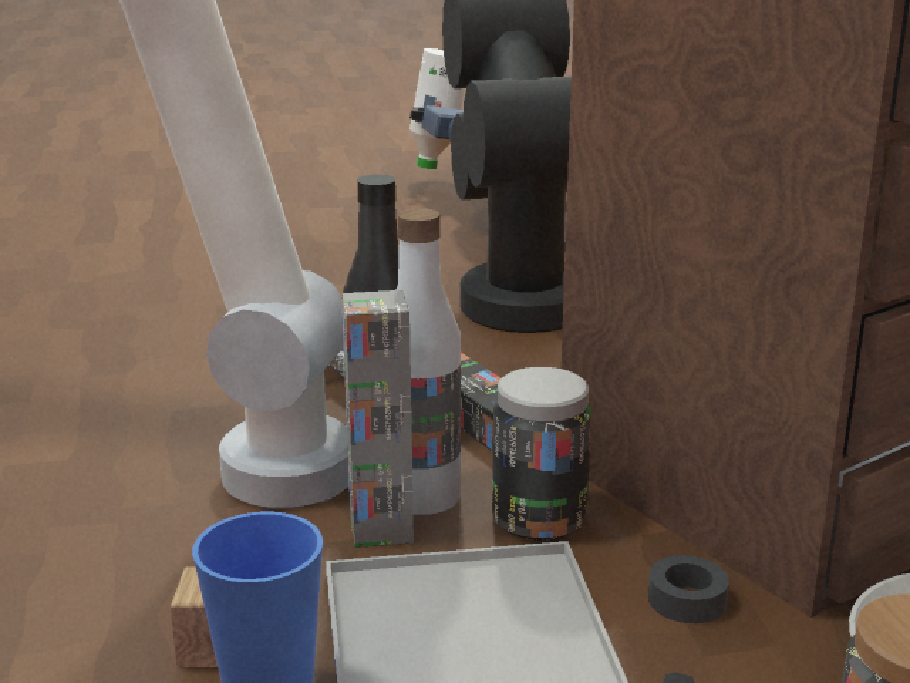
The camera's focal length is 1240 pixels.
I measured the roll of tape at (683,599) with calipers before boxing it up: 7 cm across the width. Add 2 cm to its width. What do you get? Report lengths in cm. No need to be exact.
9

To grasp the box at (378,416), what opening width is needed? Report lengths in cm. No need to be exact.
6

